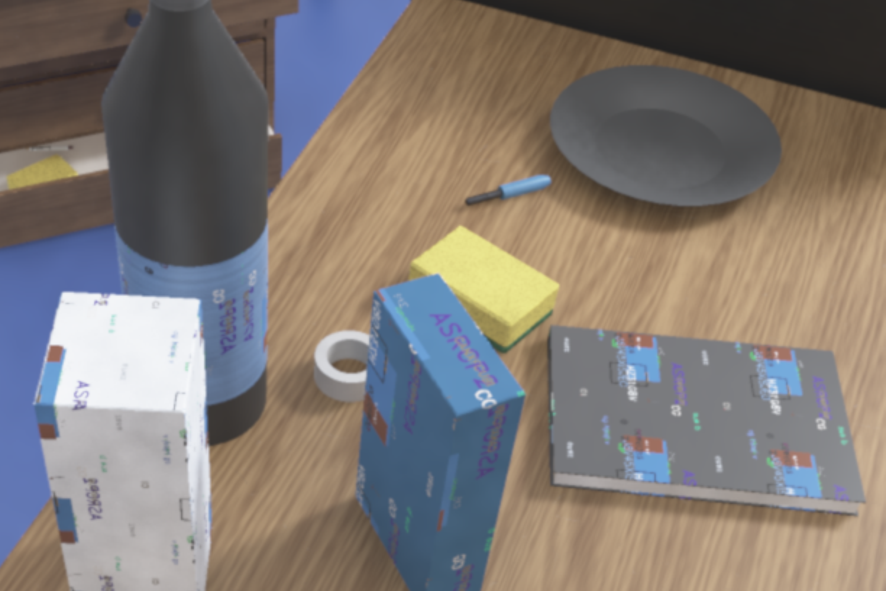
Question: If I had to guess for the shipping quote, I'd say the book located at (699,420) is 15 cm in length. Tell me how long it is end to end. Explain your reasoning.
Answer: Distance ≈ 85.0 cm
Opposite edges: (550, 406), (849, 434)
Size in the image = sqrt((849 - 550)^2 + (434 - 406)^2) = 300 px
Focal length ≈ 1310 px
Actual size = distance * size in the image / focal length = 85.0 * 300 / 1310 = 19.5 cm
